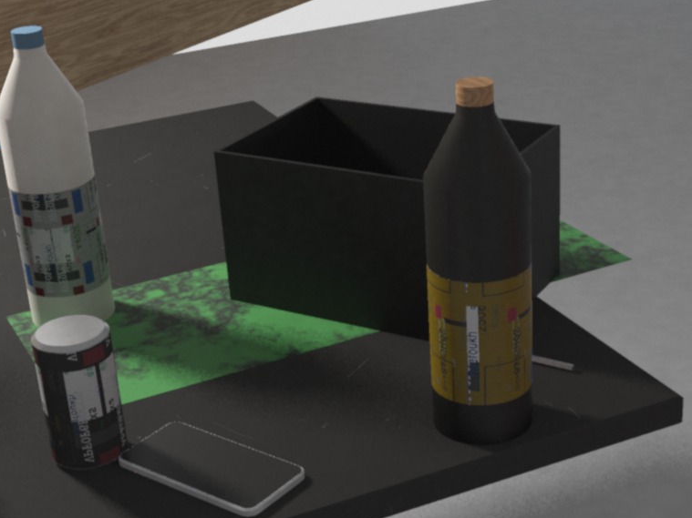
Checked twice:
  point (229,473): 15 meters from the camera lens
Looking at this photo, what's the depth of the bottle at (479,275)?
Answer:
1.089 meters
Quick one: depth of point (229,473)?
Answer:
About 1.123 meters, going by the photo. Is 15 meters a typo?
